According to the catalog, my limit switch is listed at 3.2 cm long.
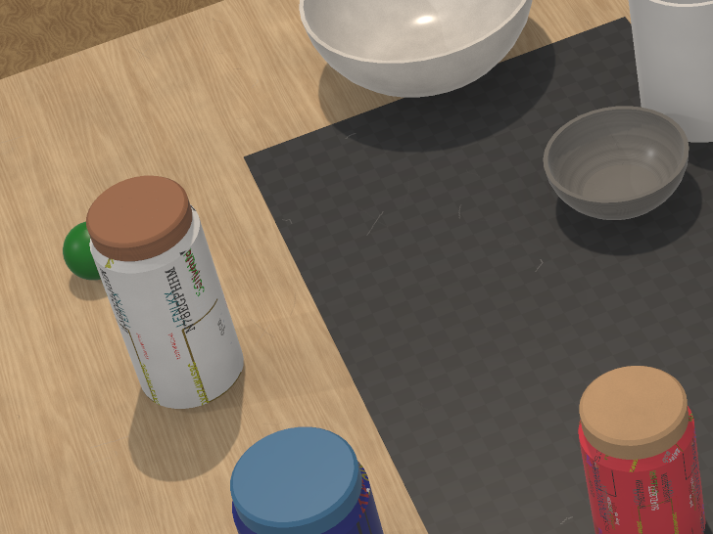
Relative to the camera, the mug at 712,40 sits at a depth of 136.6 cm.
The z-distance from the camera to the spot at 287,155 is 149.4 cm.
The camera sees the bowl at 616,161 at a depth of 141.9 cm.
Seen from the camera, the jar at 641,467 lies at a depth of 112.2 cm.
